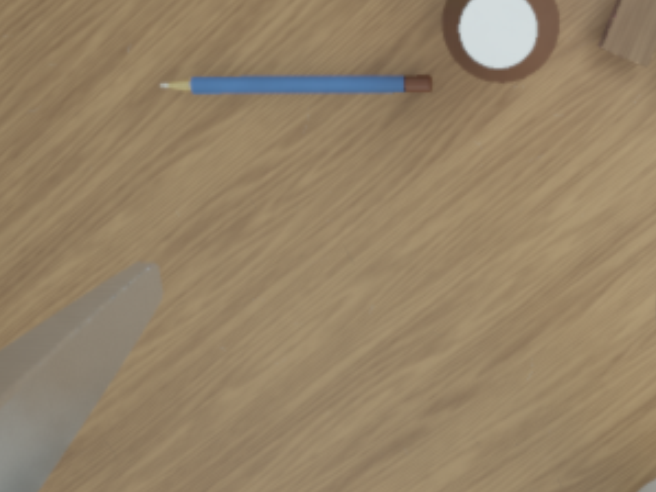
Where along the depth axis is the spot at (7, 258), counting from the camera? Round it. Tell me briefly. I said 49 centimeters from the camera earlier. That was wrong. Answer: The spot at (7, 258) is at a depth of 51 centimeters.
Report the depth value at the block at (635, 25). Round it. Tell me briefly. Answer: The range from the camera to the block at (635, 25) is 36 centimeters.
